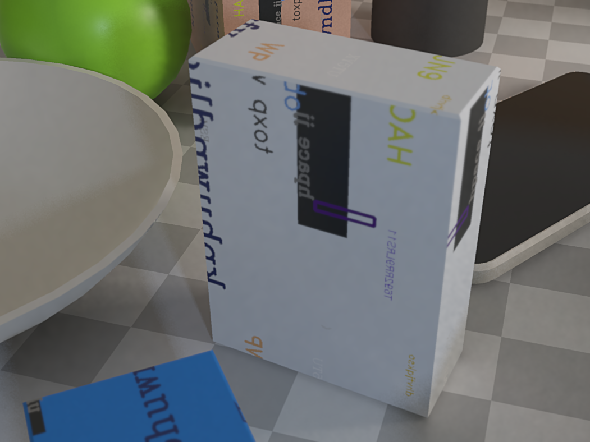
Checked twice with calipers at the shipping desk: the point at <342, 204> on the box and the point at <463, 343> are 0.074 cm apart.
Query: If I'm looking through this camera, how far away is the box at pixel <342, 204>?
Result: That's 0.2 meters.
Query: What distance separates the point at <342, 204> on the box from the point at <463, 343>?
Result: 0.074 cm can't be right. It looks like about 0.074 meters.
